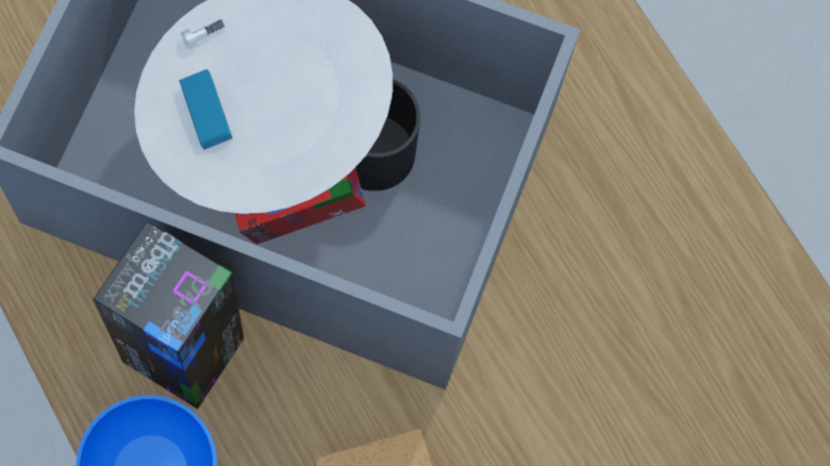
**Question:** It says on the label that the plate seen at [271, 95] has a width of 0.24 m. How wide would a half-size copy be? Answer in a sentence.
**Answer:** That comes to 0.12 m.

